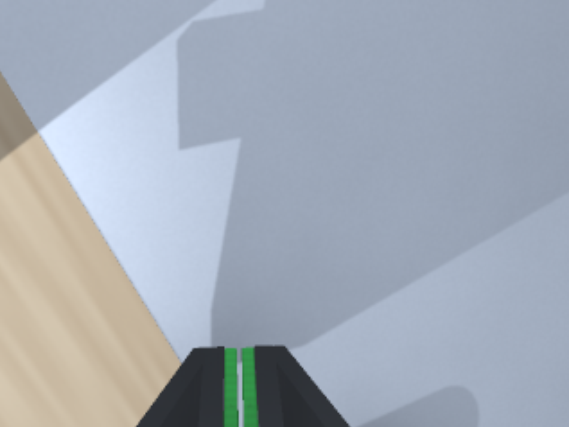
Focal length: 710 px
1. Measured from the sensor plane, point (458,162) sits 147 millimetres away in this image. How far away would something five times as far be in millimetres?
735 millimetres
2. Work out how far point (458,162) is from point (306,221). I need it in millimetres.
approximately 34 millimetres
